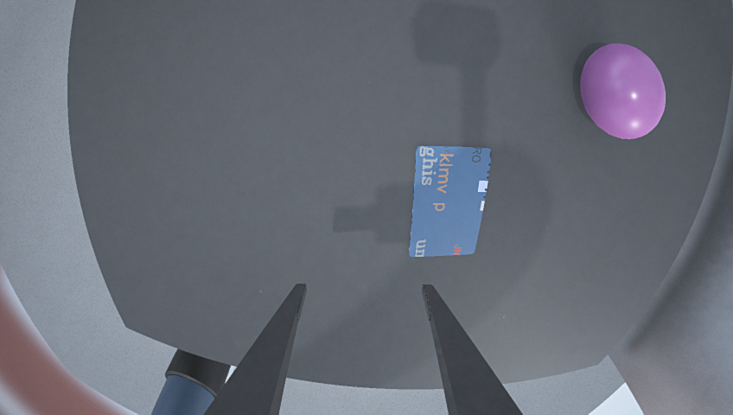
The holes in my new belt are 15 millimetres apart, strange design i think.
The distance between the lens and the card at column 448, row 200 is 193 millimetres.
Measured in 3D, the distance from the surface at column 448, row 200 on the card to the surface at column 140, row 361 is 2819 millimetres.
